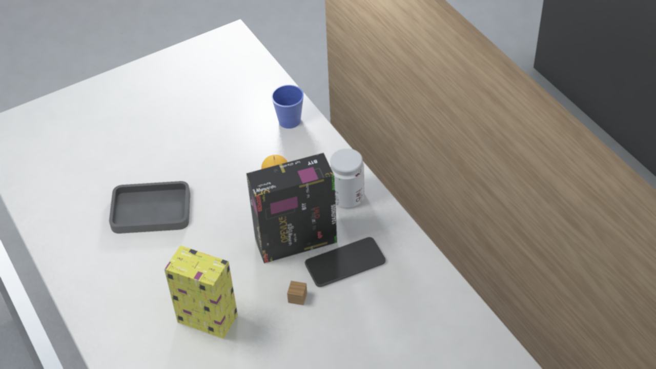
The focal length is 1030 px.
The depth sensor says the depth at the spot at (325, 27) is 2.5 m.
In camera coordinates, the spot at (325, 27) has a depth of 2.5 m.
